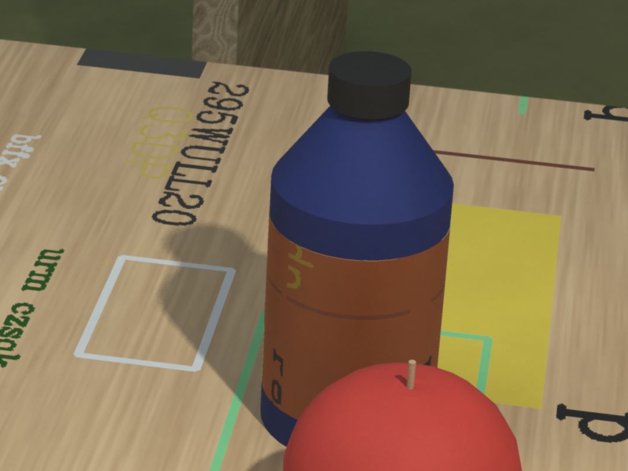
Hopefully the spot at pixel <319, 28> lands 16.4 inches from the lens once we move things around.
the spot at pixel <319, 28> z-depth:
91.1 inches
